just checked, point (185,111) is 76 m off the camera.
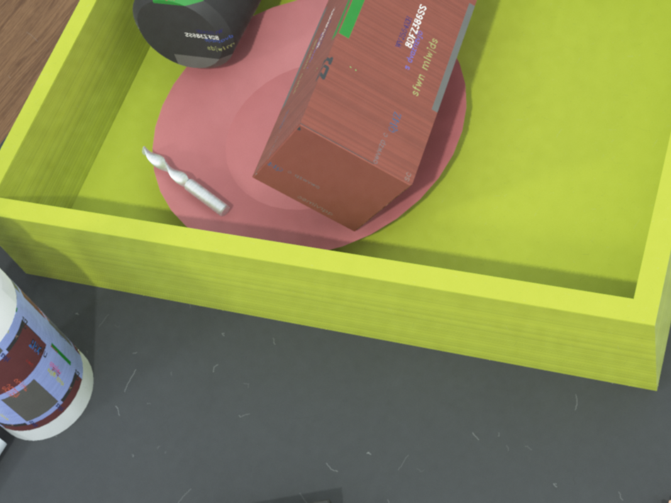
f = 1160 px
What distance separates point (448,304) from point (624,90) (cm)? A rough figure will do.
21 centimetres

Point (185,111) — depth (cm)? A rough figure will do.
76 m can't be right. It looks like about 76 centimetres.

